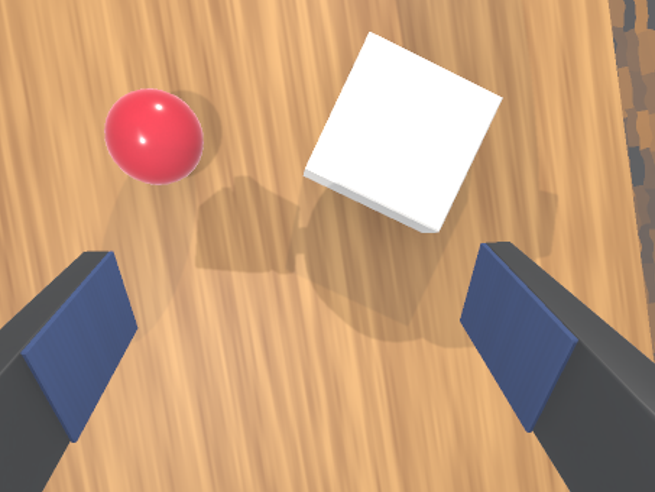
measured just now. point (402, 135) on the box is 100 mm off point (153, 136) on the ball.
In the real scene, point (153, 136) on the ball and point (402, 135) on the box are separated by 100 mm, point to point.
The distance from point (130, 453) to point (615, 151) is 279 mm.
